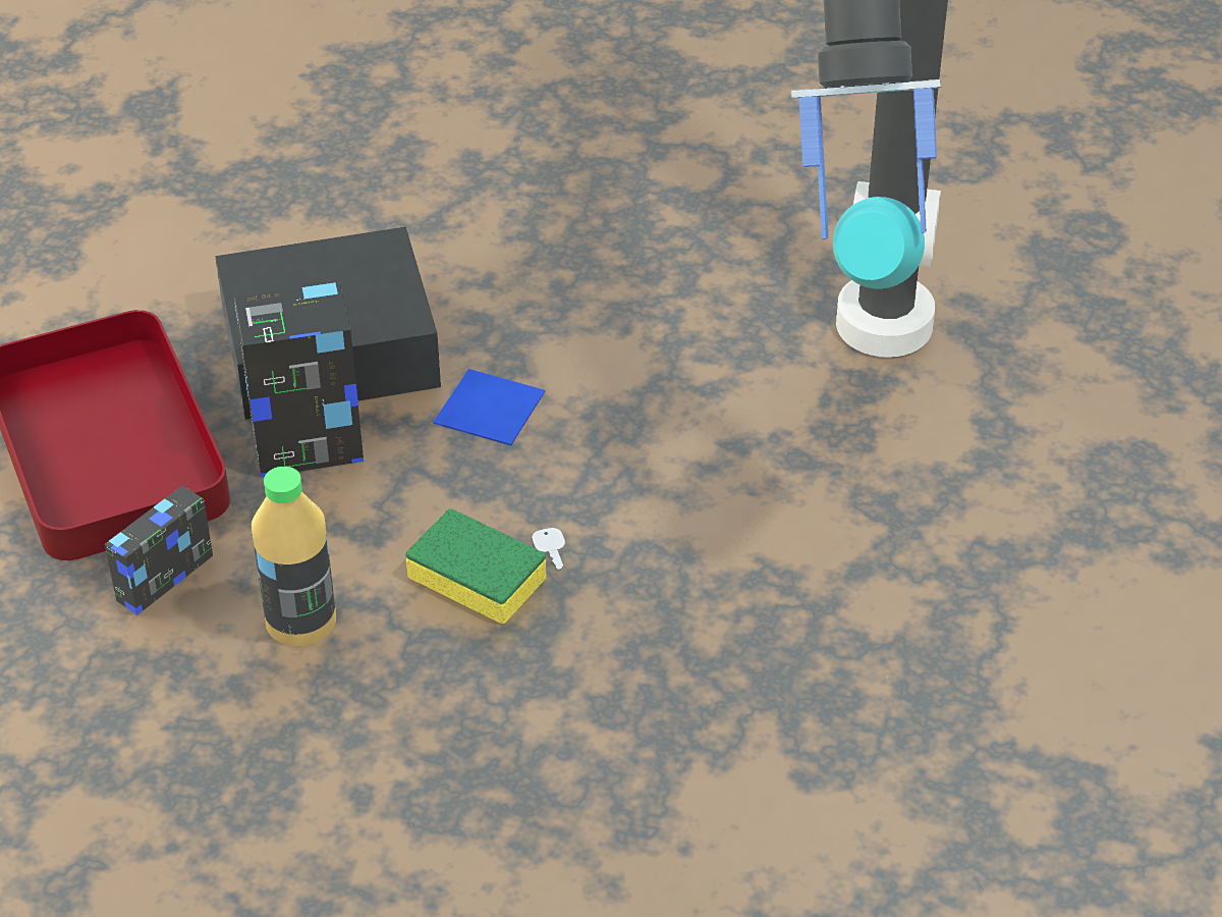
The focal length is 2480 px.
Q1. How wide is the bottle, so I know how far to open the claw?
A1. approx. 0.06 m

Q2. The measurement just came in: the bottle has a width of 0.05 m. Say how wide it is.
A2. 0.05 m

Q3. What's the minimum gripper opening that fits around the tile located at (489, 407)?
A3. approx. 0.07 m

